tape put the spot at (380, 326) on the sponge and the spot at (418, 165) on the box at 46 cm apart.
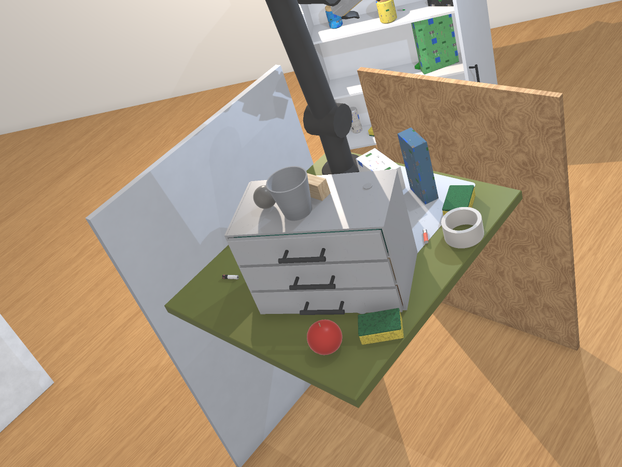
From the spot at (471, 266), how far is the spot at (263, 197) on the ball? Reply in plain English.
I get 115 cm.
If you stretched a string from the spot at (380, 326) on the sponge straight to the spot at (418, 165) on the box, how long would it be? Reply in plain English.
The stated value is 46 cm.
